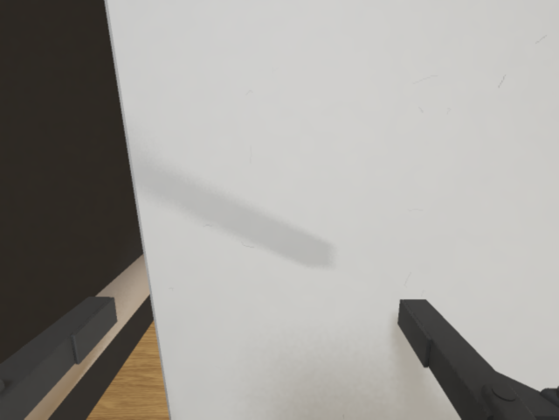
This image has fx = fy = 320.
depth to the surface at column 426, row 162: 125 mm
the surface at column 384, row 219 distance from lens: 131 mm
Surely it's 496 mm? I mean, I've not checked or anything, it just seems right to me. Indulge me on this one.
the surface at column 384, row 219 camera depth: 131 mm
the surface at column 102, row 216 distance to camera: 579 mm
